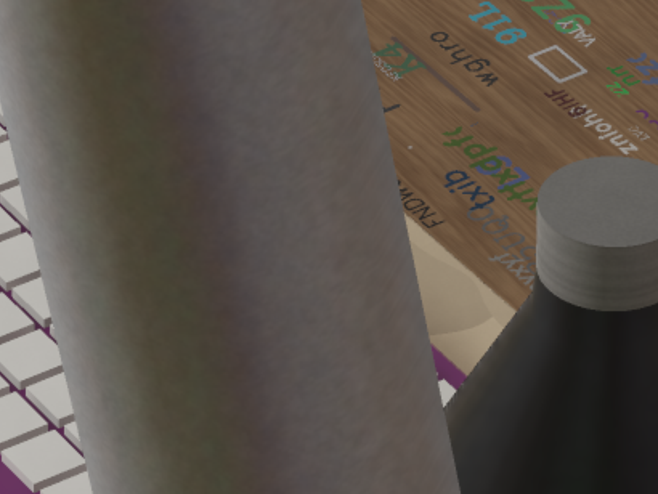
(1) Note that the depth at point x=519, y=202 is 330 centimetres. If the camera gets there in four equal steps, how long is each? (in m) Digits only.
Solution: 0.825
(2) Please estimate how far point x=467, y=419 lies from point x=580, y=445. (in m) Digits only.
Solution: 0.029
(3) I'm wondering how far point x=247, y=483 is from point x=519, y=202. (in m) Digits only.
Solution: 2.116
